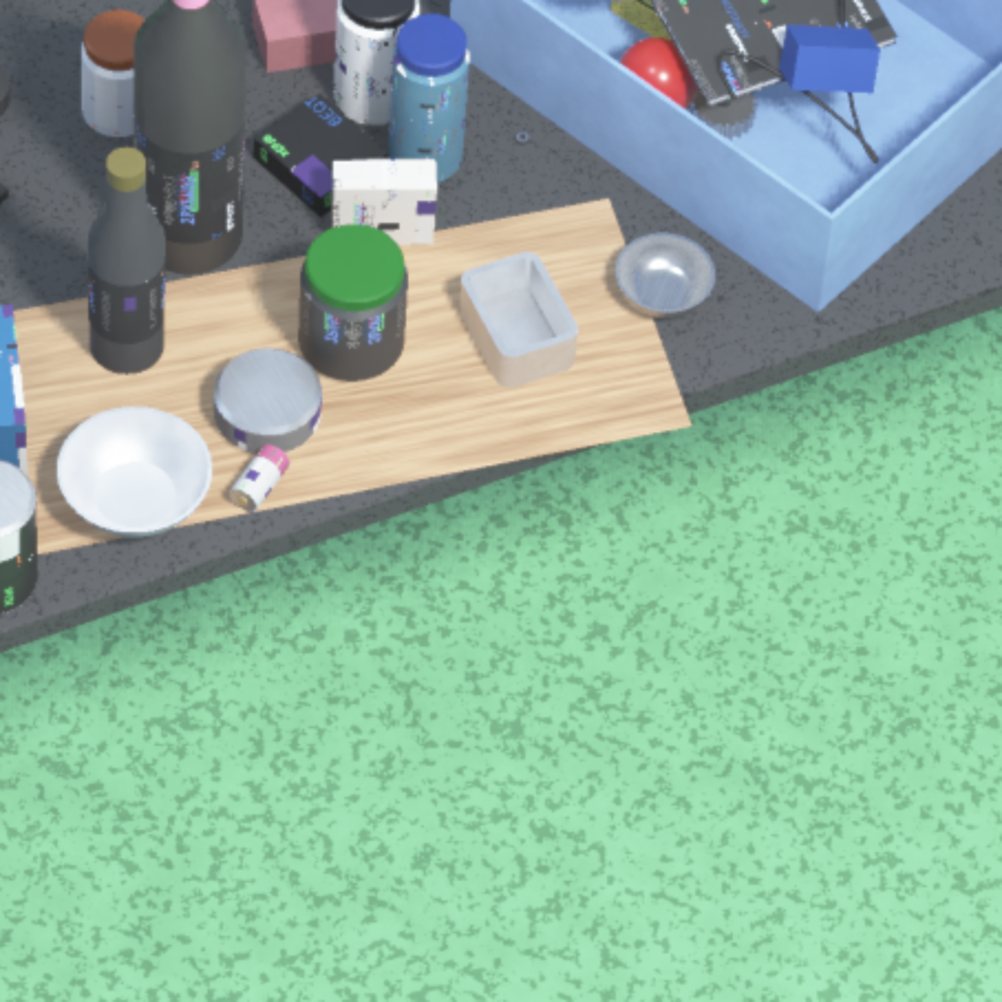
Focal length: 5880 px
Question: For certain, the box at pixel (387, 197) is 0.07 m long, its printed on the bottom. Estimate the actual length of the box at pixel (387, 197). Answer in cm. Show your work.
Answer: Physical size = 7.0 cm (your figure)
Answer: 7.0 cm
